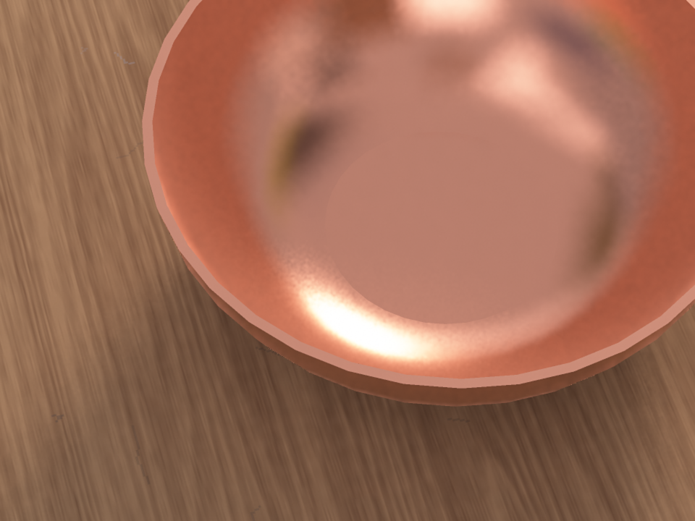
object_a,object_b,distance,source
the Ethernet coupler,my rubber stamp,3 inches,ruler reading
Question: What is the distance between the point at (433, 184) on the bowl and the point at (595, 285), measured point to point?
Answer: 2.5 inches

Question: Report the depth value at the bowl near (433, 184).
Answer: 29.4 inches

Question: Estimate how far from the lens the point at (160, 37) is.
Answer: 30.8 inches

